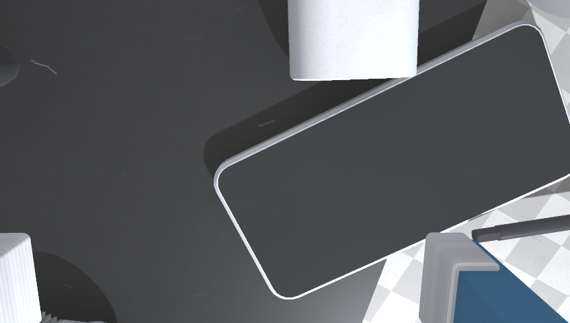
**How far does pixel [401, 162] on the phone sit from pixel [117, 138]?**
Around 12 cm.

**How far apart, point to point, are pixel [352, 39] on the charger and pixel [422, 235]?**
Around 9.6 cm.

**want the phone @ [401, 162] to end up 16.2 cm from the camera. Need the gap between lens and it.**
Around 17.4 cm.

